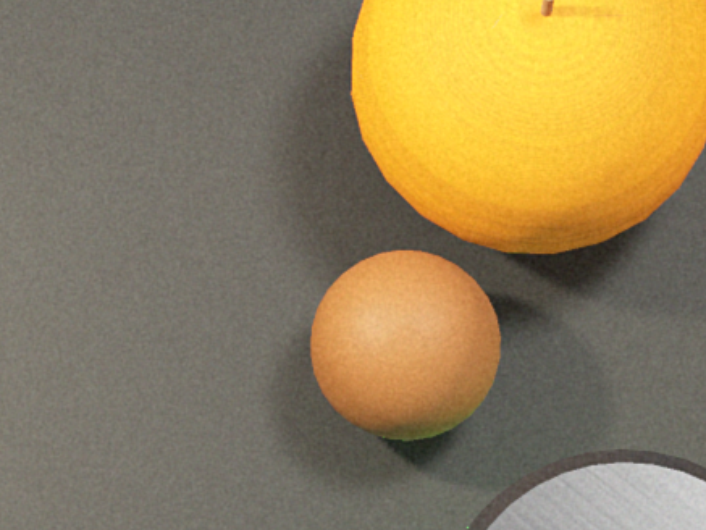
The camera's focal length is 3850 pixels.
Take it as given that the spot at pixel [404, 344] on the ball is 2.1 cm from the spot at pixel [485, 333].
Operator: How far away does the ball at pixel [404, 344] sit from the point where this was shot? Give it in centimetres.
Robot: 86 cm
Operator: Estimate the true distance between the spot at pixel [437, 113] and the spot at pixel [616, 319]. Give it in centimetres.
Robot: 8.5 cm
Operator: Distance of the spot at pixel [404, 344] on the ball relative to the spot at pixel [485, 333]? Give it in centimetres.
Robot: 2.1 cm
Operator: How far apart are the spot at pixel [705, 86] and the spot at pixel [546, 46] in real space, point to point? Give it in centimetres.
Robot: 4.3 cm
